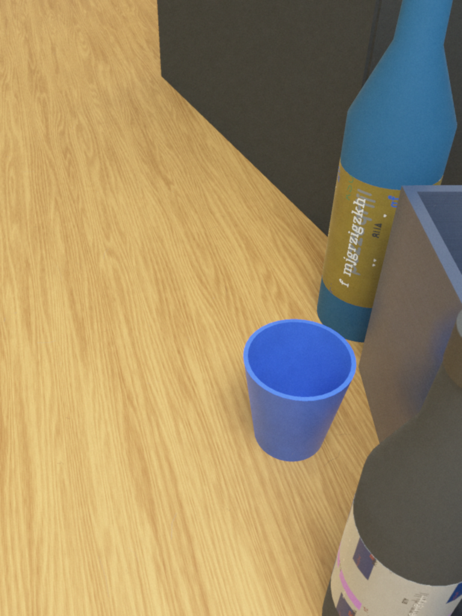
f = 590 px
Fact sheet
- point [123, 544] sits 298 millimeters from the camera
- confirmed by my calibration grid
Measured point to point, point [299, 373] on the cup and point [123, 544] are 134 millimeters apart.
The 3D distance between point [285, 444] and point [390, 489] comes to 138 millimeters.
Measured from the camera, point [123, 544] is 298 millimeters away.
